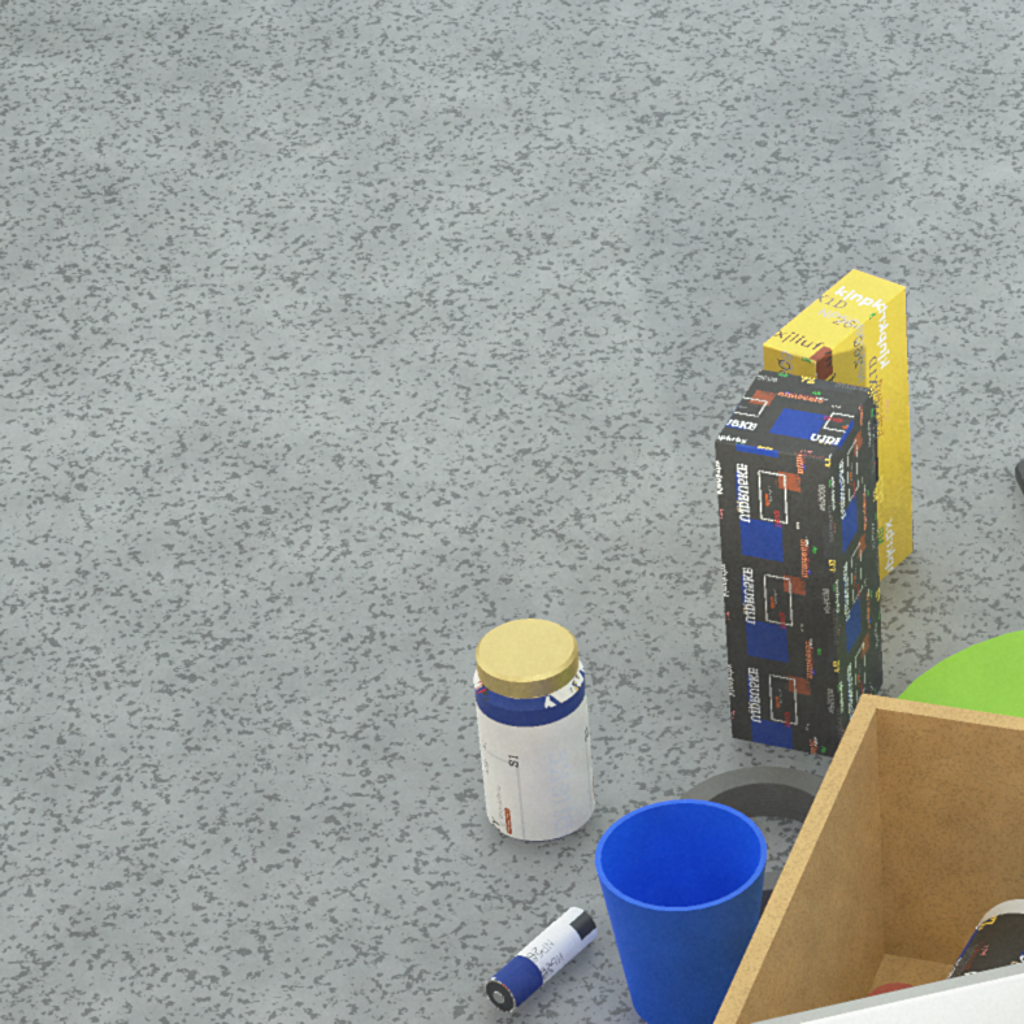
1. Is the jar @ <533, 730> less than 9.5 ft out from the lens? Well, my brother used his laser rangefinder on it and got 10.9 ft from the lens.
no
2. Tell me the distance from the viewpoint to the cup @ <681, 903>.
10.7 ft
